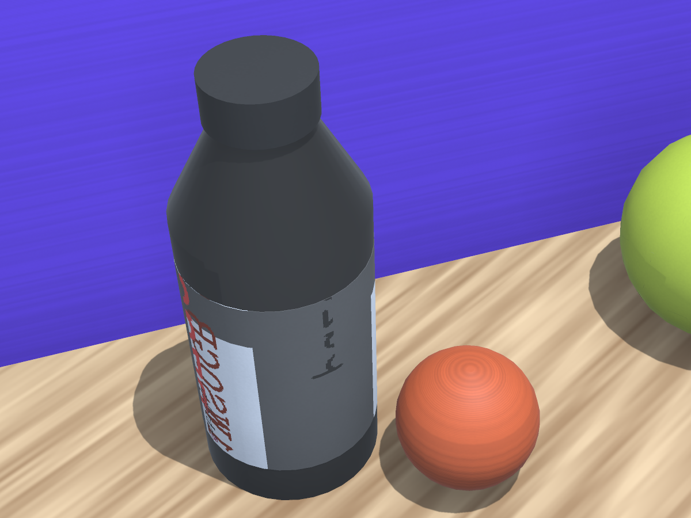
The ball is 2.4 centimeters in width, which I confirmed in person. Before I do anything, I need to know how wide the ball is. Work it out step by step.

Real span = 2.4 cm (given)
So the width is 2.4 cm.
